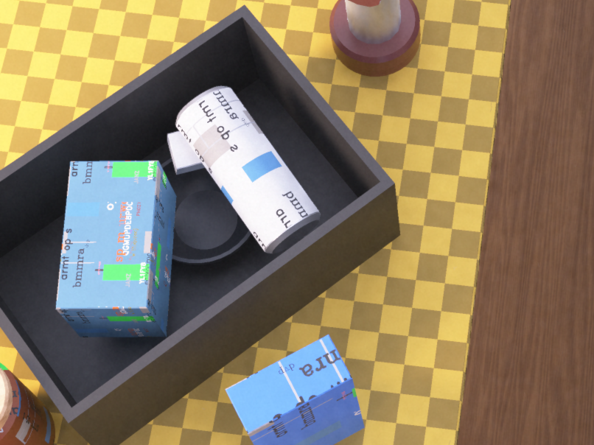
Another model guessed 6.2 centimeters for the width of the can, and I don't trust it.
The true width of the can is 5.3 centimeters.
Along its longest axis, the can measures 13.8 centimeters.
